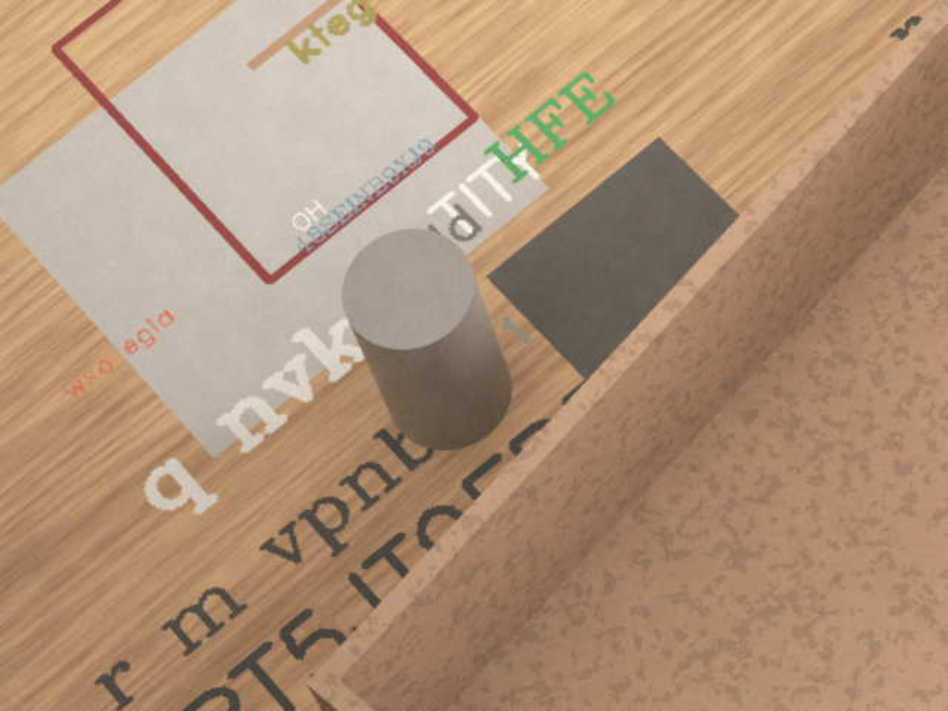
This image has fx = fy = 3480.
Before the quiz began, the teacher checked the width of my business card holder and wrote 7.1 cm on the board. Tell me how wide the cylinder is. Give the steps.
Depth ≈ 95.3 cm
Opposite edges: (369, 365), (487, 313)
Apparent size = √((487 − 369)² + (365 − 313)²) = 129 px
Physical size = depth × apparent size / focal length = 95.3 × 129 / 3480 = 3.5 cm
